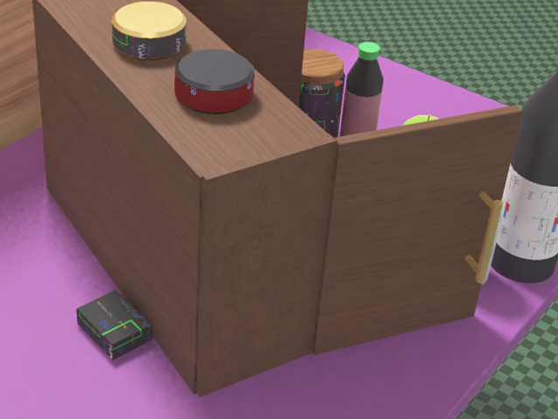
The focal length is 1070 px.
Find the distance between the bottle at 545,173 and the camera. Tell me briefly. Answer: Roughly 1305 millimetres from the viewpoint.
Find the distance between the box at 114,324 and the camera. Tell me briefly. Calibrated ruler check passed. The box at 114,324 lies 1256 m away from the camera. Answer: It looks closer to 1256 millimetres, so I'd double-check that 1256 m.
